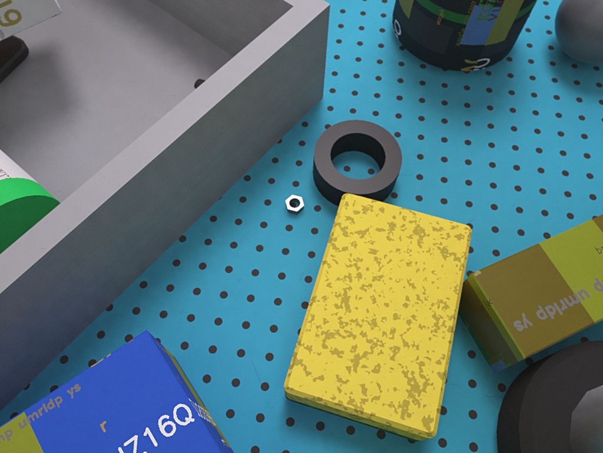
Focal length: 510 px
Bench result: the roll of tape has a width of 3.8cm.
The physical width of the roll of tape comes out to 3.8cm.
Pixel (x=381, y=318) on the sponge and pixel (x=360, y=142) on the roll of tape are 8.6cm apart.
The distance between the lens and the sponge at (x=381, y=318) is 17.9cm.
